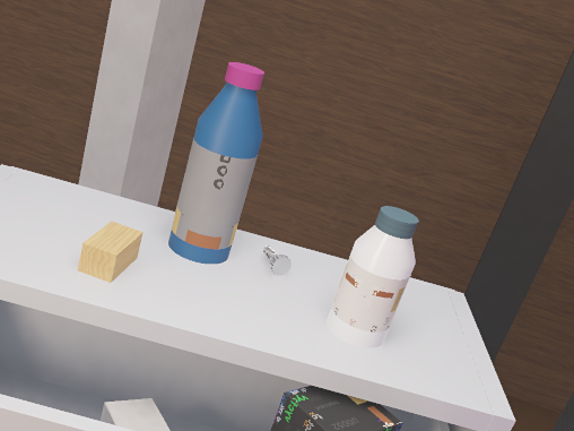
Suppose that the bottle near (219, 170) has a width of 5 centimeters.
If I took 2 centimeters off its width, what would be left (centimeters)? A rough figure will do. 3
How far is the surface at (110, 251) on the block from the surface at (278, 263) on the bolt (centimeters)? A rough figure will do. 15
